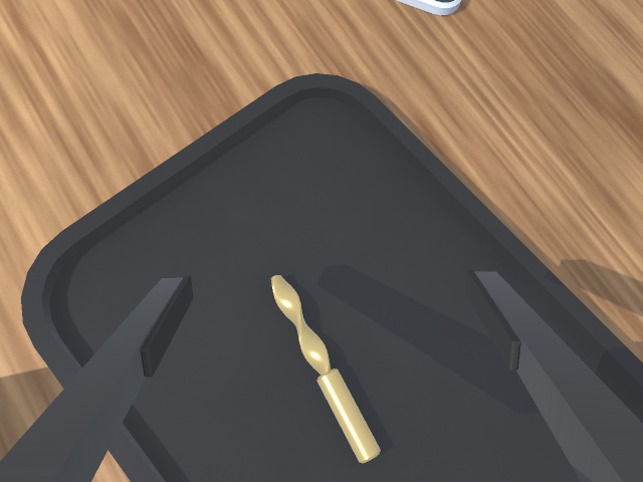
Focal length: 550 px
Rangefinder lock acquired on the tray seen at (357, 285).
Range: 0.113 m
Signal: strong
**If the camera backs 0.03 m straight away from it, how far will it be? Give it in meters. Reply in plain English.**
That would be 0.143 m.

